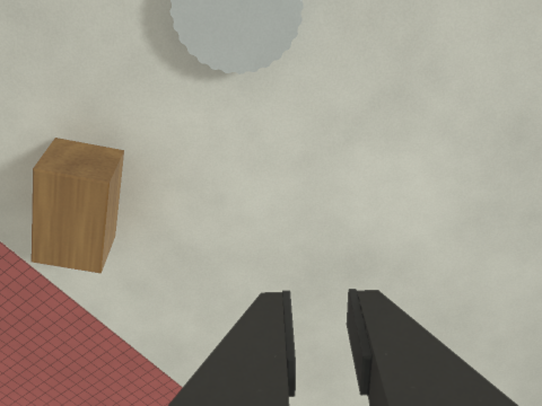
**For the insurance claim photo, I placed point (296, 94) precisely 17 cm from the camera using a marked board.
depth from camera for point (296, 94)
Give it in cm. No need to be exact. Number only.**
17

